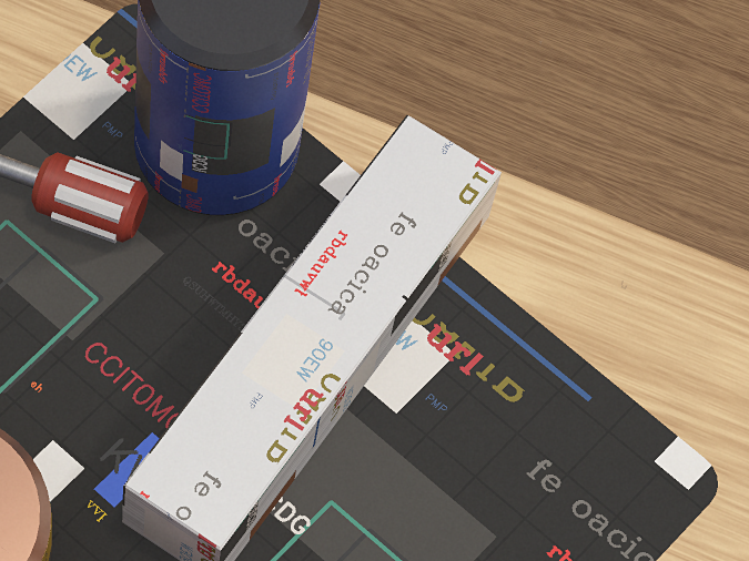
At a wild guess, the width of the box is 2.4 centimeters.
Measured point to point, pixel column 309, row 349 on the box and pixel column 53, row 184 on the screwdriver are 12.4 centimeters apart.
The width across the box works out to 5 centimeters.
